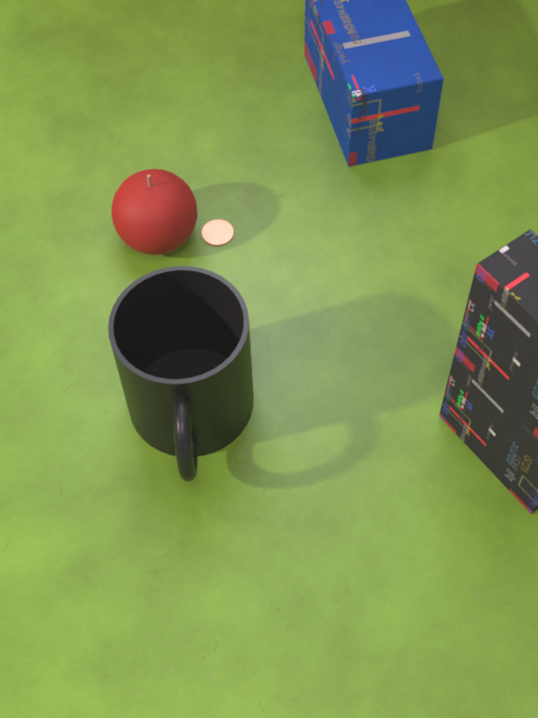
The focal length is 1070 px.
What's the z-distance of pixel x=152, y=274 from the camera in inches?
The distance between the lens and pixel x=152, y=274 is 25 inches.
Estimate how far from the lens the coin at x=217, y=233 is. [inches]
The coin at x=217, y=233 is at a depth of 31 inches.
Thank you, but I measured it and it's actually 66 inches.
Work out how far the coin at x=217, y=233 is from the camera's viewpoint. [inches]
The camera sees the coin at x=217, y=233 at a depth of 66 inches.
